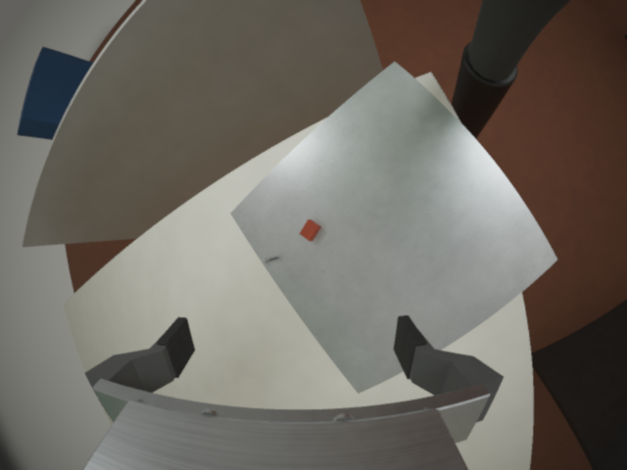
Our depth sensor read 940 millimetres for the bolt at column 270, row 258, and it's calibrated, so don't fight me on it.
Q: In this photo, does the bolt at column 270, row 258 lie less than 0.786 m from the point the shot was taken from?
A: No.
